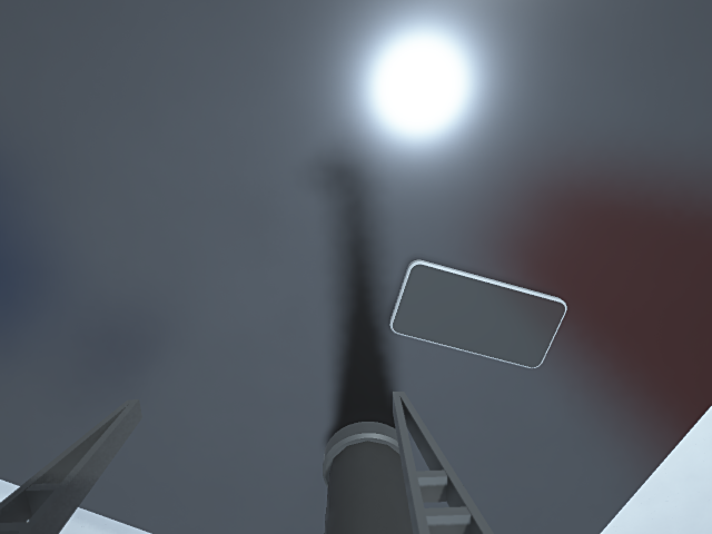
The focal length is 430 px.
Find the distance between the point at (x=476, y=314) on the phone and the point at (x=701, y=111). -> 235 mm
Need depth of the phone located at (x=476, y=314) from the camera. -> 377 mm
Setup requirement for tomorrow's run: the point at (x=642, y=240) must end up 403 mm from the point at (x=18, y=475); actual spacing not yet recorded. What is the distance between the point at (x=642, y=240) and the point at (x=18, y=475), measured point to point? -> 644 mm
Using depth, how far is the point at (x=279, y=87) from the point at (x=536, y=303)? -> 279 mm
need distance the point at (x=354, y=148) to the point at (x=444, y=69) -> 90 mm
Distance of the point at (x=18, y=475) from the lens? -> 441 mm
